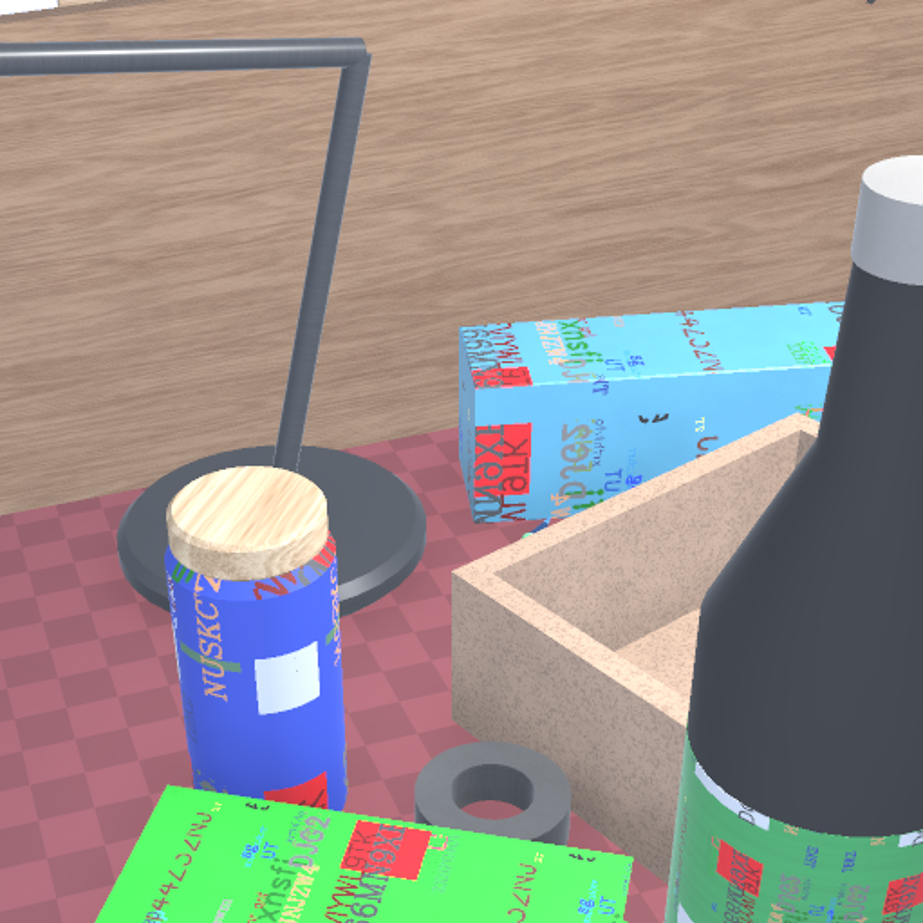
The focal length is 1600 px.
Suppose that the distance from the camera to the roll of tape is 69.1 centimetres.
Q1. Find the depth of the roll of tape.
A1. 69.1 centimetres

